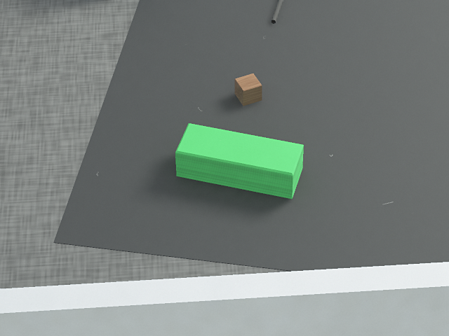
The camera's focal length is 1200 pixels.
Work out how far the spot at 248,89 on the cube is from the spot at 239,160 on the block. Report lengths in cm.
approximately 11.5 centimetres
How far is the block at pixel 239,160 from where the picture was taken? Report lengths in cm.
approximately 109.4 centimetres
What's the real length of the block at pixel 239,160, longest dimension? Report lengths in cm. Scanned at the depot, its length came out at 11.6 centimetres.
11.6 centimetres
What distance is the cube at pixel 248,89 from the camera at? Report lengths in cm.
approximately 118.3 centimetres
